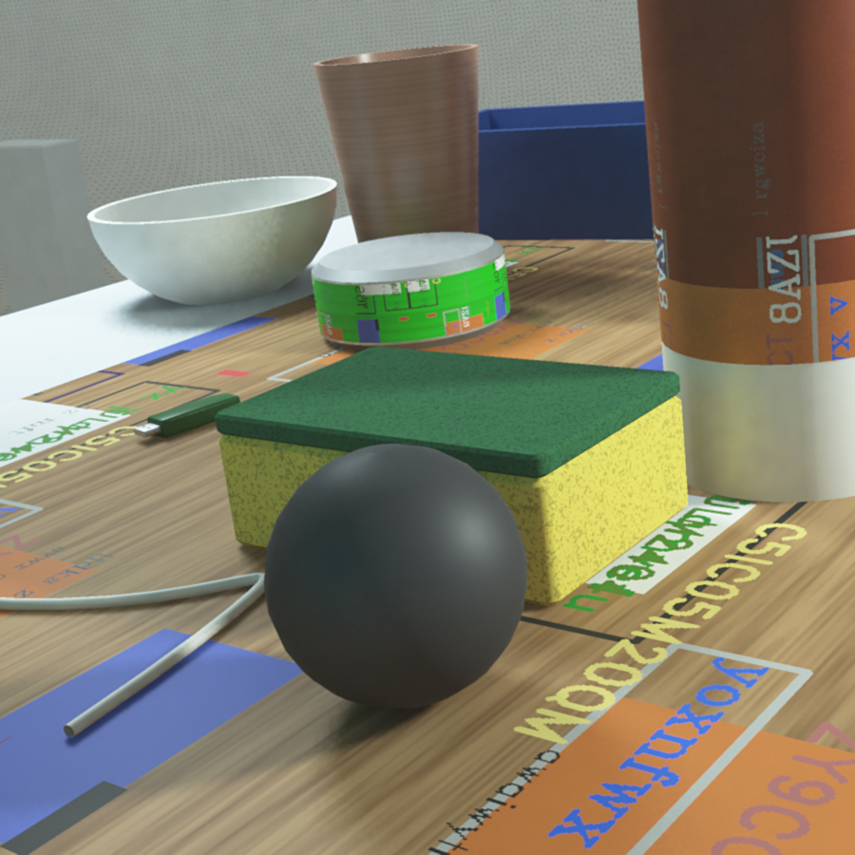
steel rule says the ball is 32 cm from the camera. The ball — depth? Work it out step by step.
Distance ≈ 32.0 cm (from the question)
No estimate is needed, so the answer is 32.0 cm.
